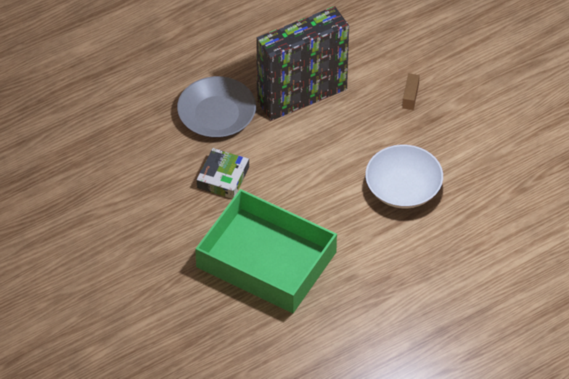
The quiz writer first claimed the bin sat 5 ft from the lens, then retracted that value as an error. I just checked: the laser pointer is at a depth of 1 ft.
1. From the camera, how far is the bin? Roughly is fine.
Roughly 16 ft.
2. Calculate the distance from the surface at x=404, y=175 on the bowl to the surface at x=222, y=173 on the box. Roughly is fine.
Looks like 1 ft.
